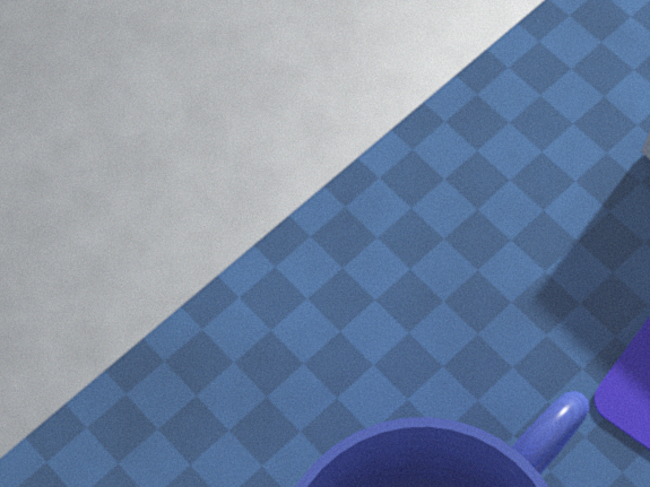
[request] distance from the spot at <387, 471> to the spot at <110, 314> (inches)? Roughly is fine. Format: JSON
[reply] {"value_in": 42}
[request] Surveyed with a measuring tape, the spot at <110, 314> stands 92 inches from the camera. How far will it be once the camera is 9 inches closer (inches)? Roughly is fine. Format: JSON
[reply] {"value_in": 83}
